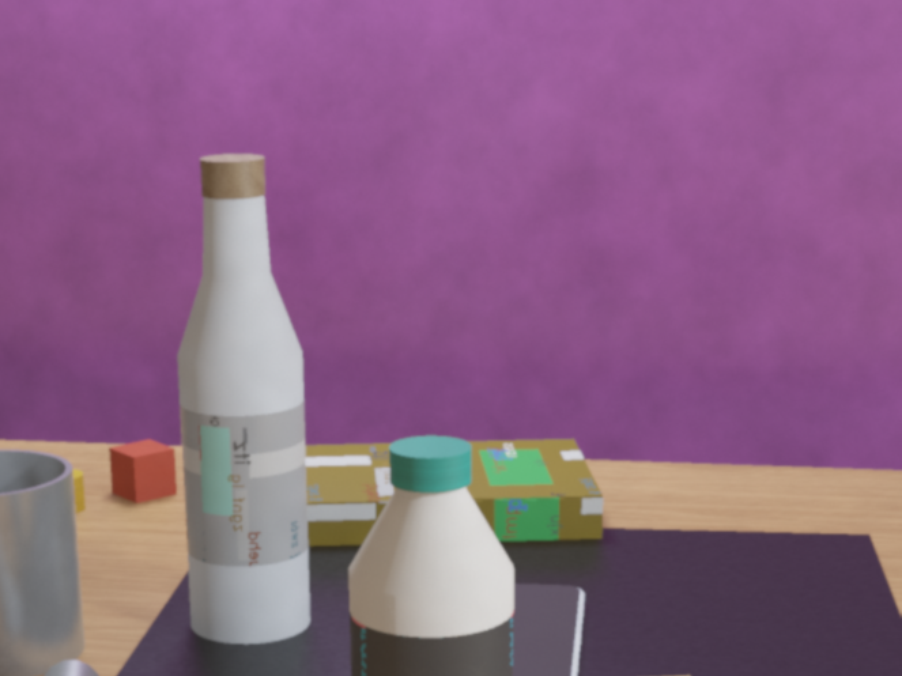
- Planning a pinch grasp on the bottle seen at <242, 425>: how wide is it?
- roughly 5.8 cm
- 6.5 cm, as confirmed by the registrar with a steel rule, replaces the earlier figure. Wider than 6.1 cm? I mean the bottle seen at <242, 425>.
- yes
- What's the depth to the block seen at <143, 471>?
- roughly 127.2 cm
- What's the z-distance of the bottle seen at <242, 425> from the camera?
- roughly 98.1 cm
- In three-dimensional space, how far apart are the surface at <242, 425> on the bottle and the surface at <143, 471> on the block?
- roughly 30.5 cm
